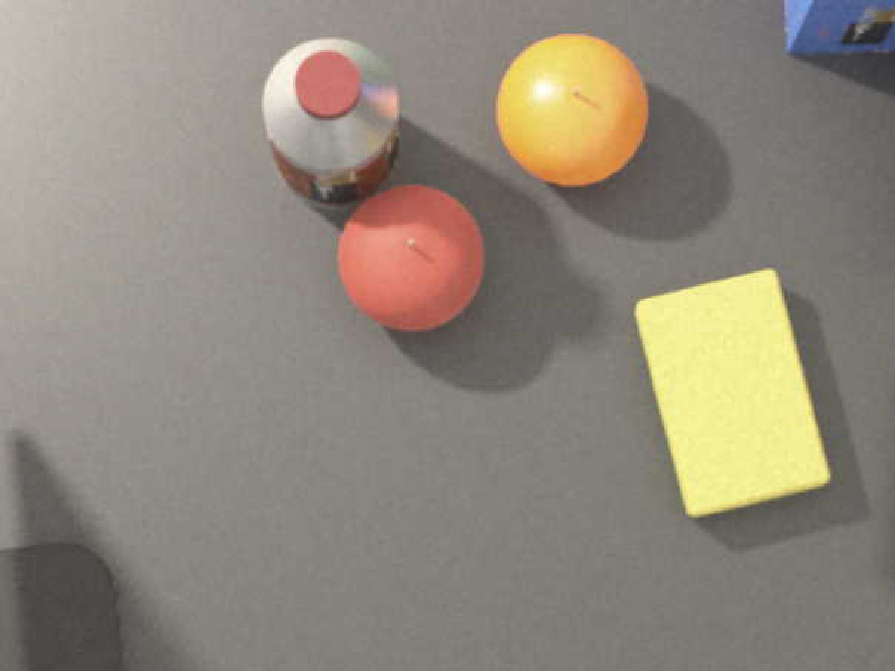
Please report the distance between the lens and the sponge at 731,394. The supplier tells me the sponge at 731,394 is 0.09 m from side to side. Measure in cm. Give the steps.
Physical size: about 9.0 cm (given)
Opposite edges: (659, 412), (801, 376)
Size in pixels = sqrt((801 - 659)^2 + (412 - 376)^2) = 146 px
Focal length: about 3160 px
Distance = focal length * physical size / size in pixels = 3160 * 9.0 / 146 = 194.8 cm
